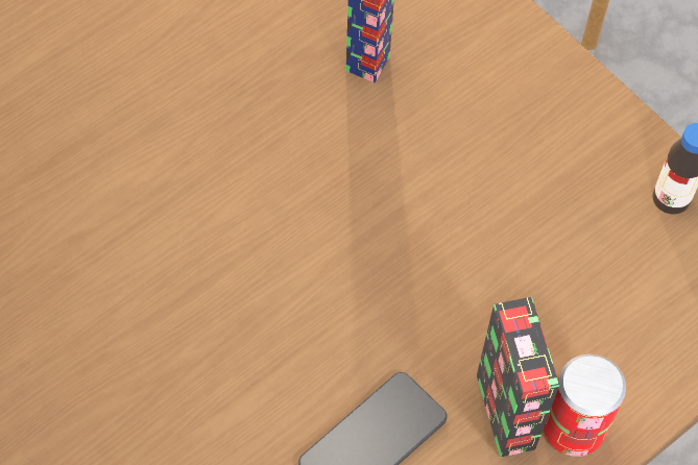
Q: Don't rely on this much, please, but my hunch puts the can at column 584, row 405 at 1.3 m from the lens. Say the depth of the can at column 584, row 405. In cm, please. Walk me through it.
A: Physical size ≈ 6.0 cm
Endpoints: (555, 396), (615, 416)
Apparent size = √((615 - 555)² + (416 - 396)²) = 63 px
Focal length ≈ 1530 px
Depth = focal length · physical size / apparent size = 1530 · 6.0 / 63 = 145.7 cm
